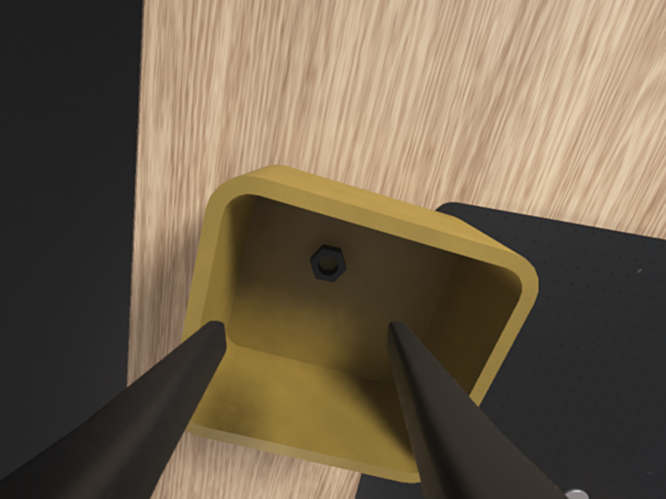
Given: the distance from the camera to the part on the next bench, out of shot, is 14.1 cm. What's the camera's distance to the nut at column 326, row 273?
20.1 cm.

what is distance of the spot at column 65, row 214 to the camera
115.7 cm.

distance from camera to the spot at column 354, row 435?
18.2 cm.

